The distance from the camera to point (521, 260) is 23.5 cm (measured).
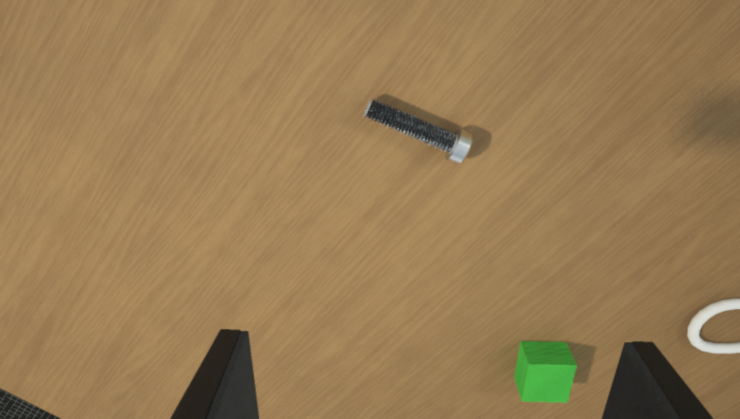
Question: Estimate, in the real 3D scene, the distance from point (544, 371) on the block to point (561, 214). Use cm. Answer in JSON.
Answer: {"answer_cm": 7.8}

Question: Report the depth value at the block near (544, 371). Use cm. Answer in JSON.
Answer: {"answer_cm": 24.1}

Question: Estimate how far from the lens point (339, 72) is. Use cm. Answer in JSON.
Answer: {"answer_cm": 19.9}

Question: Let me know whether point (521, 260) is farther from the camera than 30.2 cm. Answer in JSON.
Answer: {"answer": false}

